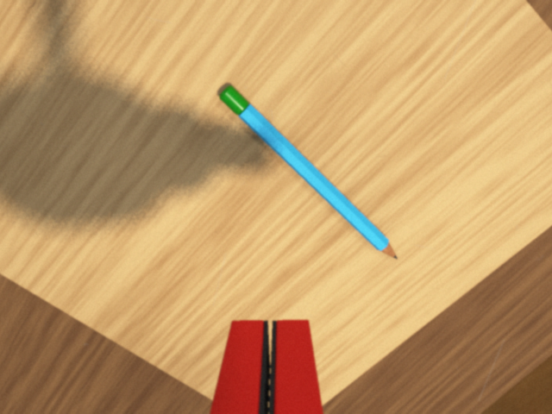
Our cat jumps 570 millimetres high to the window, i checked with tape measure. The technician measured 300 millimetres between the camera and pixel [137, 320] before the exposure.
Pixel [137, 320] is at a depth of 300 millimetres.
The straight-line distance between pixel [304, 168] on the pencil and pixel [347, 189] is 28 millimetres.
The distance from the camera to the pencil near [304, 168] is 245 millimetres.
